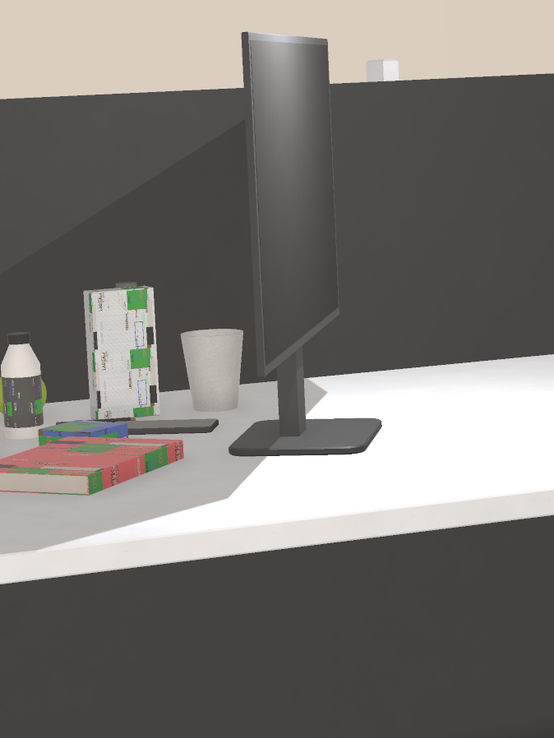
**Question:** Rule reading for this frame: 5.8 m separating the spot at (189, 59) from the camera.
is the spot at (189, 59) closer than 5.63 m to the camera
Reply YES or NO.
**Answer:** NO.

